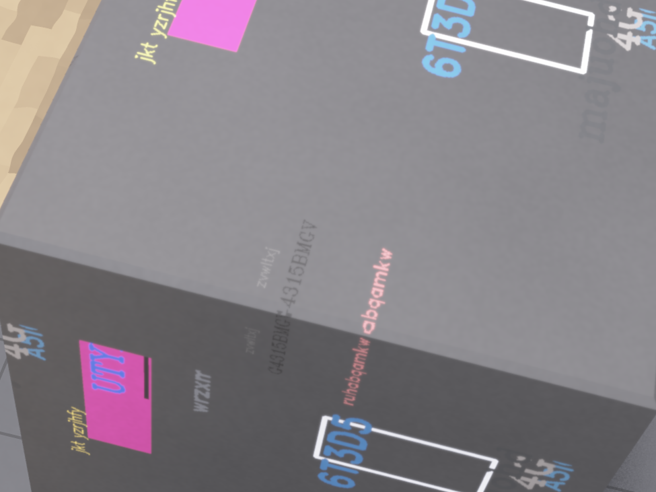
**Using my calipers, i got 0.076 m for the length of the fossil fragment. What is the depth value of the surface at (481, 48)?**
0.141 m

